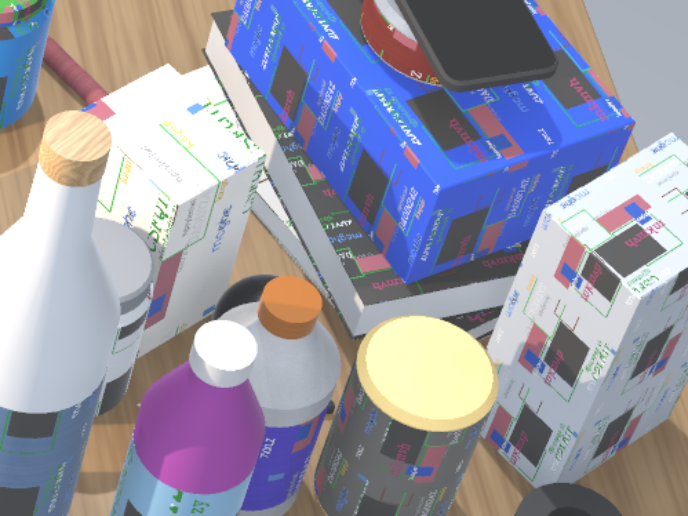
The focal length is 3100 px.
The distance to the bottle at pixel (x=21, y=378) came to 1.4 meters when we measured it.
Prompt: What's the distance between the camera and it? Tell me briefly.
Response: The bottle at pixel (x=21, y=378) sits 1.4 meters from the camera.

